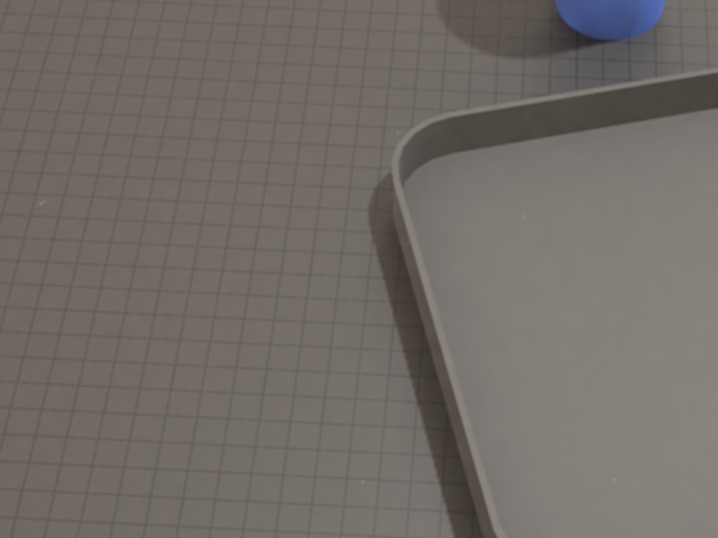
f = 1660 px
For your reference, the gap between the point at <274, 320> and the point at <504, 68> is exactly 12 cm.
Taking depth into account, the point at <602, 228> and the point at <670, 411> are 6.6 cm apart.
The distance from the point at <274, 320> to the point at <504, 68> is 12 cm.
